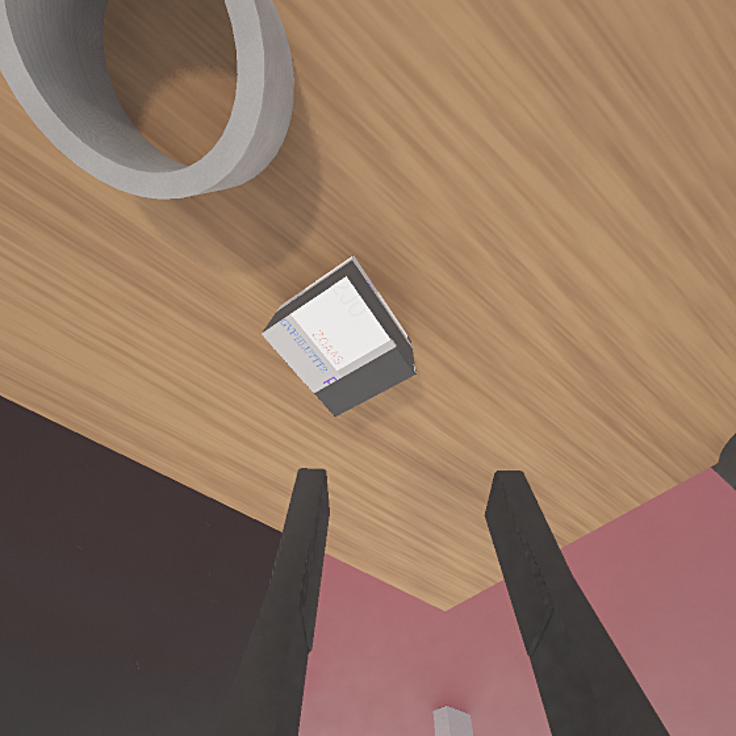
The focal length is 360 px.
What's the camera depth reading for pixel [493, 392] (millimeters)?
244 millimeters

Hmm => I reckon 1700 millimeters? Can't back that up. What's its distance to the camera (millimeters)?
244 millimeters

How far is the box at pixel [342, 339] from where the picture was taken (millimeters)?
181 millimeters

